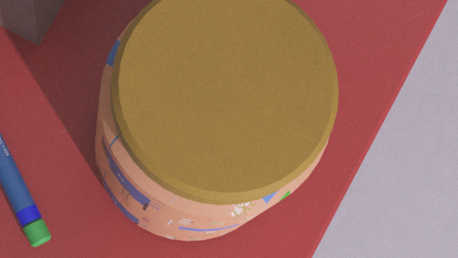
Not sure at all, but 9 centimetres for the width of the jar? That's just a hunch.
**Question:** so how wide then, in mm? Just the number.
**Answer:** 70

